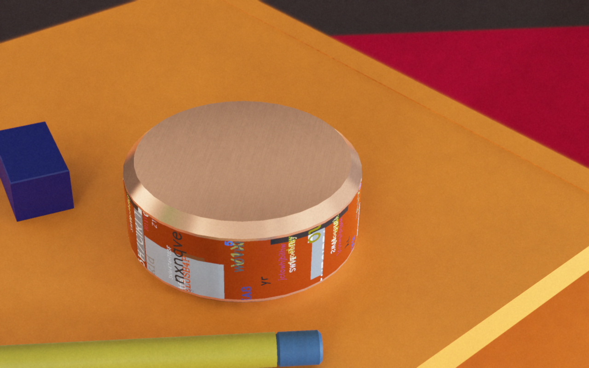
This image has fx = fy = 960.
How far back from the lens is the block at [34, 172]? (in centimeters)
35.9 cm
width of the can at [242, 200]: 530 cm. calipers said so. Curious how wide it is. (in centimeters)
About 8.1 cm, going by the photo. Is 530 cm a typo?
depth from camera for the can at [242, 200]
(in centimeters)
31.9 cm
